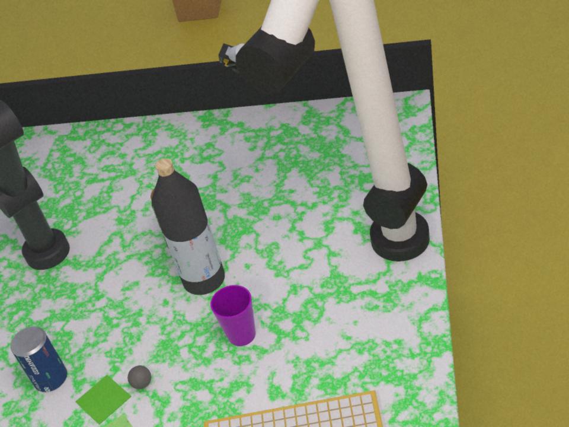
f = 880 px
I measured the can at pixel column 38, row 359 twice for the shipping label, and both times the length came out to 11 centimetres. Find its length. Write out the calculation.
Real span = 11.0 cm (as stated)
So the length is 11.0 cm.
